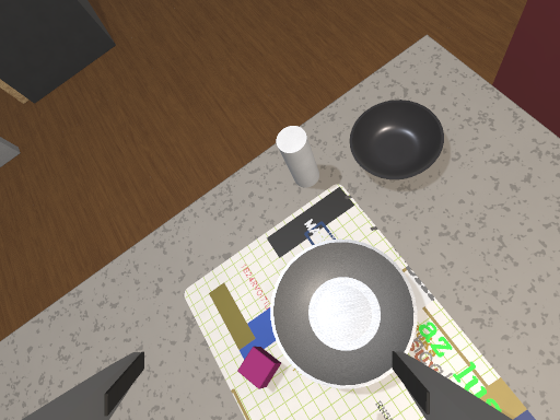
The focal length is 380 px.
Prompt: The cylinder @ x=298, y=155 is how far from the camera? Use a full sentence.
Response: The depth at the cylinder @ x=298, y=155 is 38.2 centimetres.

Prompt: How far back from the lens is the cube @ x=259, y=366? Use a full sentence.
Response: Seen from the camera, the cube @ x=259, y=366 lies at a depth of 36.9 centimetres.

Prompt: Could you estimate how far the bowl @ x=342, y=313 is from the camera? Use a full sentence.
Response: The distance from the camera to the bowl @ x=342, y=313 is 39 centimetres.

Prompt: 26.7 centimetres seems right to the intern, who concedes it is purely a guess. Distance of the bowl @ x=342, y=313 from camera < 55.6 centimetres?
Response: yes

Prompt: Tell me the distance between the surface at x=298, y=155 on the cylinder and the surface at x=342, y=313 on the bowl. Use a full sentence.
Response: The vector from the surface at x=298, y=155 on the cylinder to the surface at x=342, y=313 on the bowl has a length of 16.8 centimetres.

